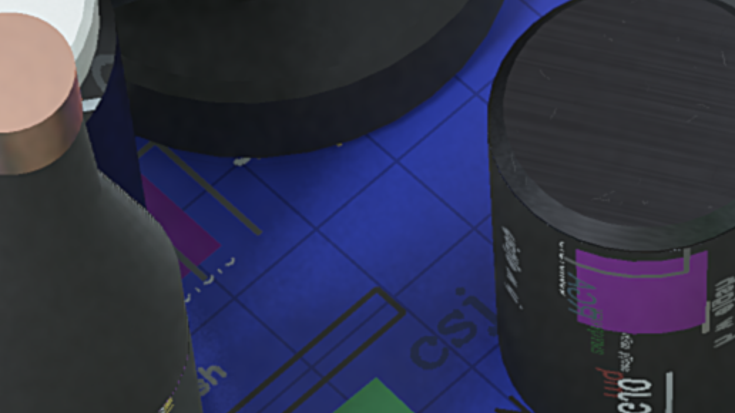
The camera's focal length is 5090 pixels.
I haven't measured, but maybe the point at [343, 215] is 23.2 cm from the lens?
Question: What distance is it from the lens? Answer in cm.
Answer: ~131.4 cm

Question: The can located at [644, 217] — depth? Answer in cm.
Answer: ~118.2 cm

